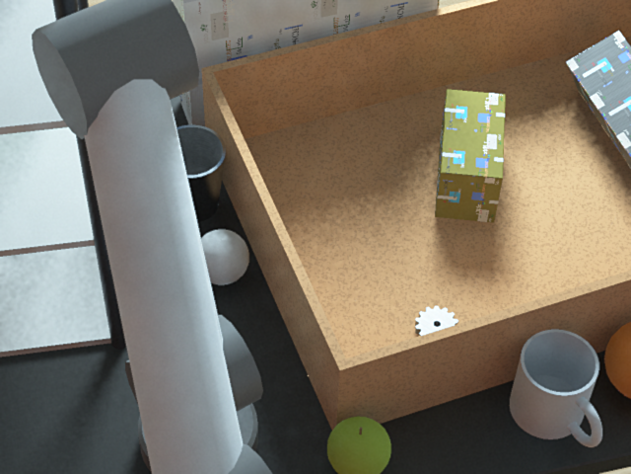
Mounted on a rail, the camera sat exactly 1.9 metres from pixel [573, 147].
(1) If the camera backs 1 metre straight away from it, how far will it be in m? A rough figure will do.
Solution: 2.9 metres
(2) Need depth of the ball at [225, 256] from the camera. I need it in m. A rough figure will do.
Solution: roughly 1.7 metres
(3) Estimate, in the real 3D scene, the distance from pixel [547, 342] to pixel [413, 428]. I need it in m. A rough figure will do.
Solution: roughly 0.2 metres
